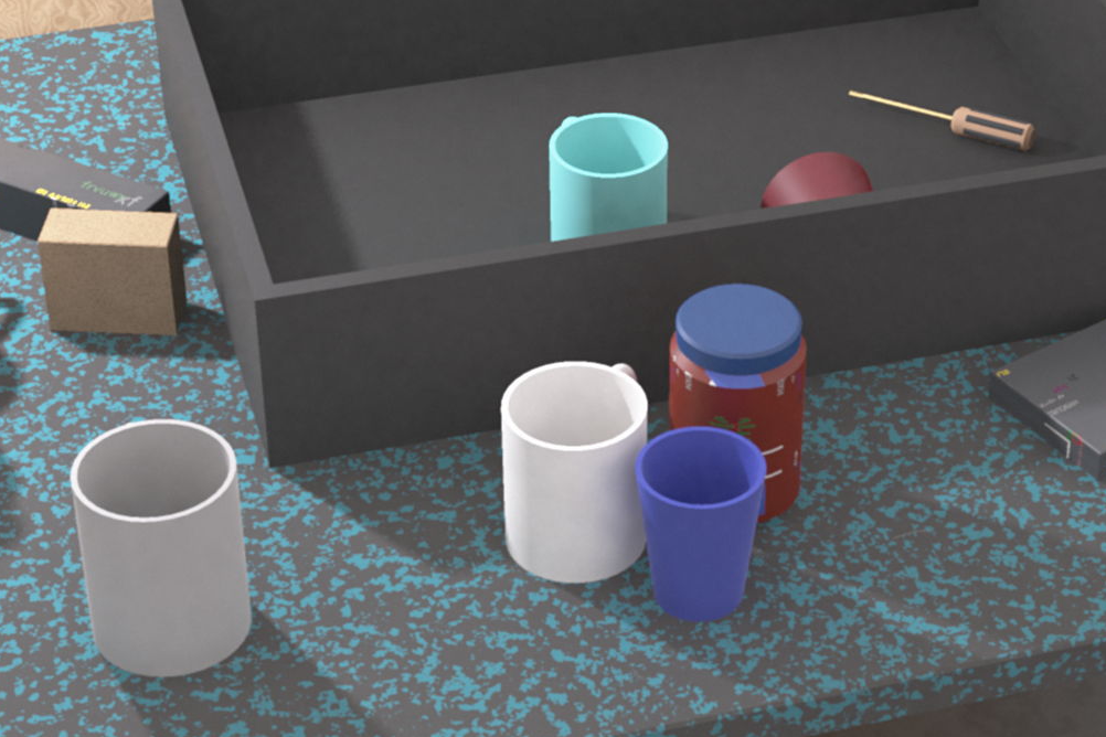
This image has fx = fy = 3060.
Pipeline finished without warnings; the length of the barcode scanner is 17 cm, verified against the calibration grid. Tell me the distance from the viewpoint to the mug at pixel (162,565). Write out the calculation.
True size ≈ 13.7 cm
Opposite edges: (146, 420), (181, 674)
Size in pixels = sqrt((181 - 146)^2 + (674 - 420)^2) = 256 px
Distance from the camera = focal length * true size / size in pixels = 3060 * 13.7 / 256 = 163.8 cm
